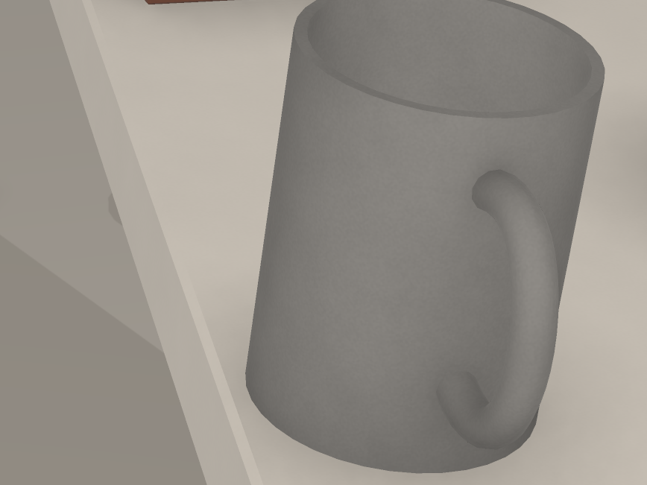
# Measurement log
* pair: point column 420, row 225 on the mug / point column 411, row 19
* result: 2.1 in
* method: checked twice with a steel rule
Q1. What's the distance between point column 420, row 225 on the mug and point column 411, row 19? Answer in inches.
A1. 2.1

